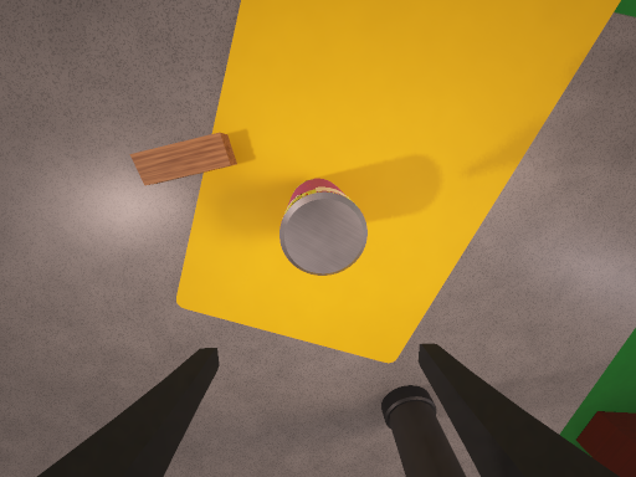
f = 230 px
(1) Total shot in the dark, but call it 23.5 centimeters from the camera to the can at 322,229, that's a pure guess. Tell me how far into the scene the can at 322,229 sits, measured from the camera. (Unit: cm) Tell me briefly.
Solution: 16.6 centimeters from the camera.
